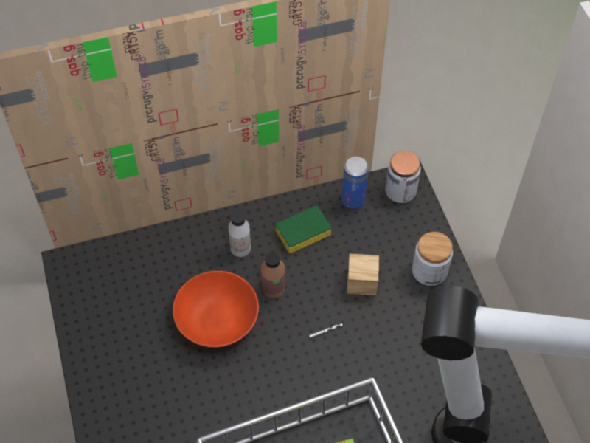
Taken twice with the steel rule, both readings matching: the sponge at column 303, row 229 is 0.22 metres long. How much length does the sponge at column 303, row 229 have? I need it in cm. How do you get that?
Real span ≈ 22.0 cm, as given
So the length is 22.0 cm.
